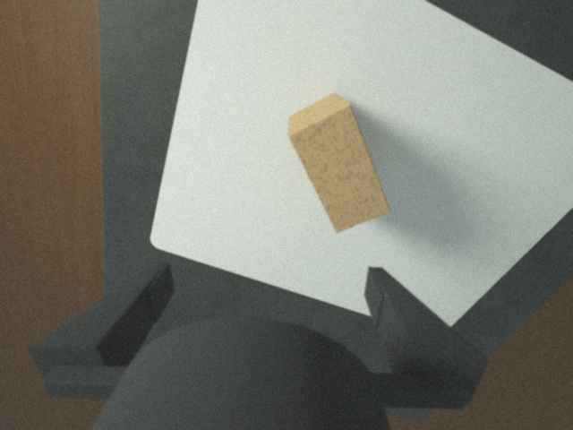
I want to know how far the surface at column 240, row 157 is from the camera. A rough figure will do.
Approx. 26 centimeters.
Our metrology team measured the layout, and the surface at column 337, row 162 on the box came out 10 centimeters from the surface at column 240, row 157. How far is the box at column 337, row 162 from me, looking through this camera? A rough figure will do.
Approx. 17 centimeters.
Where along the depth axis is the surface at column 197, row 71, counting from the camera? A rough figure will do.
Approx. 21 centimeters.
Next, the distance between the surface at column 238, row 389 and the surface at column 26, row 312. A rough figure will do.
Approx. 206 centimeters.
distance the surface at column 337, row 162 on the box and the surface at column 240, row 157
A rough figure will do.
10 centimeters.
